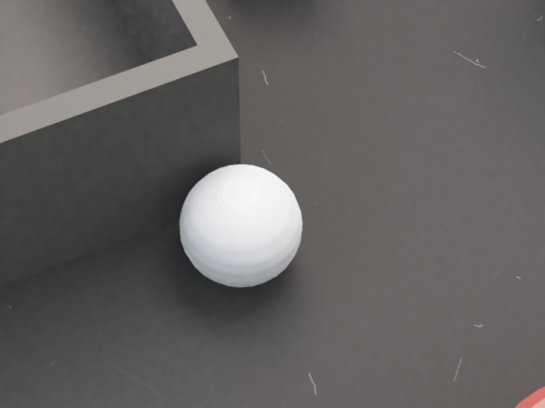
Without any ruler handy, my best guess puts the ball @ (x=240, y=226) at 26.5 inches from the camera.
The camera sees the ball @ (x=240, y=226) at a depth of 15.8 inches.
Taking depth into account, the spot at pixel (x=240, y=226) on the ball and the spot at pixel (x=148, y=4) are 3.4 inches apart.
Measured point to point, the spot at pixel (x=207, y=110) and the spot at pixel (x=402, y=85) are 4 inches apart.
